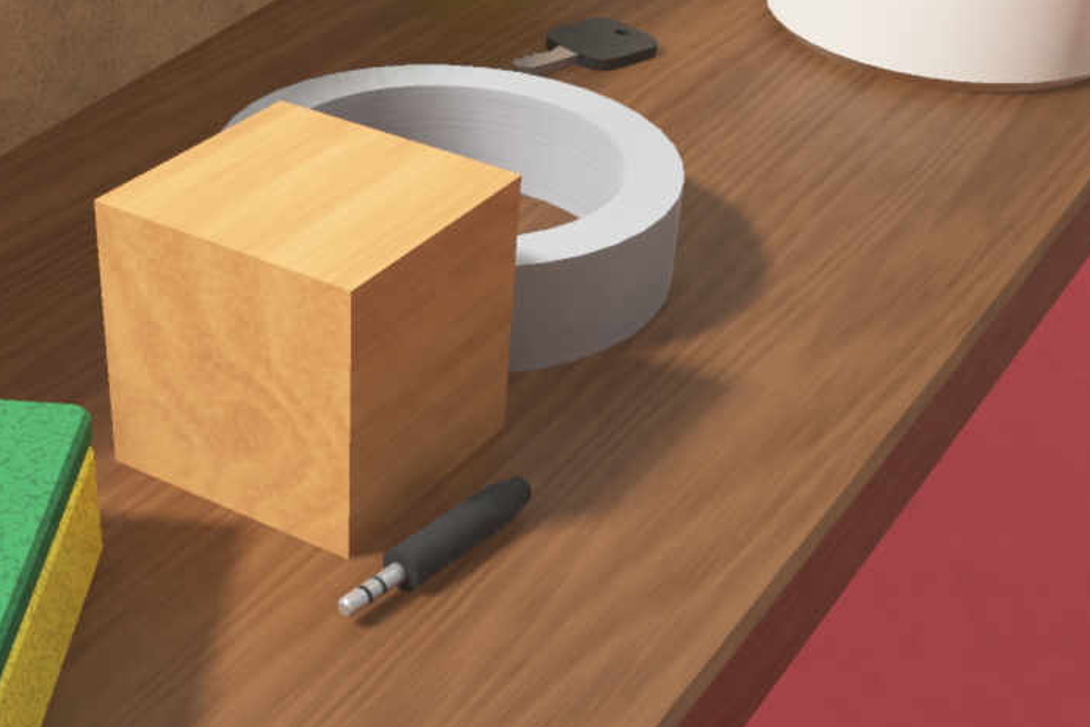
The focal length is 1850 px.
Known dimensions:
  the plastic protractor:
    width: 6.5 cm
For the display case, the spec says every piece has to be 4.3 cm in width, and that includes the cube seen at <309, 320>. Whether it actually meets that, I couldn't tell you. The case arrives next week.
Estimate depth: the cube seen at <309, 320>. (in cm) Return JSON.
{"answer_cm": 29.5}
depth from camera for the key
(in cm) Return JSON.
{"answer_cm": 50}
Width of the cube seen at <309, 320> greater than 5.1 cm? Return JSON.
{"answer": true}
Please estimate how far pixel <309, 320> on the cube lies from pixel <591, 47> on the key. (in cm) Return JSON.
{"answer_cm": 23.7}
